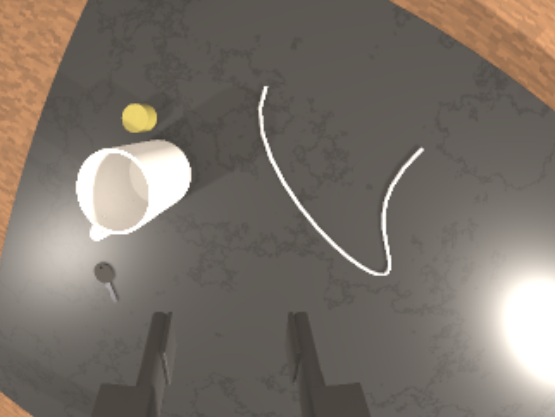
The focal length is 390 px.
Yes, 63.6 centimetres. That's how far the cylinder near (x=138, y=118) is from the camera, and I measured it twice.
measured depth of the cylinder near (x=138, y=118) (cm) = 63.6
